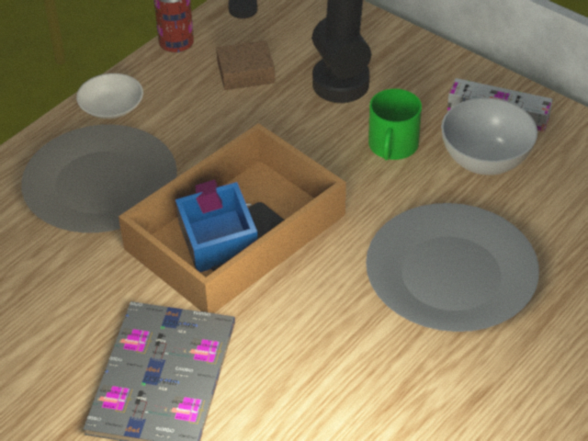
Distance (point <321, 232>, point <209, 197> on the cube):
0.19 metres
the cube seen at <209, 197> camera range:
2.02 metres
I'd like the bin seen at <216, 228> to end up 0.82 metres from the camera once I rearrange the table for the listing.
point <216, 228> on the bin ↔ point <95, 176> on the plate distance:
0.25 metres
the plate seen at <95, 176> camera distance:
2.18 metres
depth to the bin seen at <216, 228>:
2.07 metres
